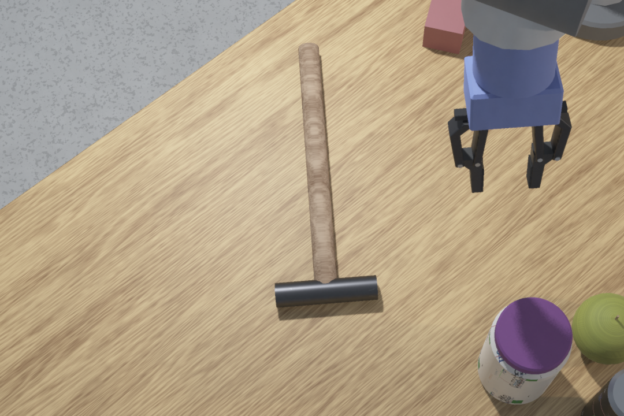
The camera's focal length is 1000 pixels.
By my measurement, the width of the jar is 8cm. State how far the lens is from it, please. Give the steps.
Physical size = 8.0 cm (your figure)
Edges: (488, 333), (560, 369)
Size in pixels = sqrt((560 - 488)^2 + (369 - 333)^2) = 80 px
Distance = focal length * physical size / size in pixels = 1000 * 8.0 / 80 = 100.0 cm
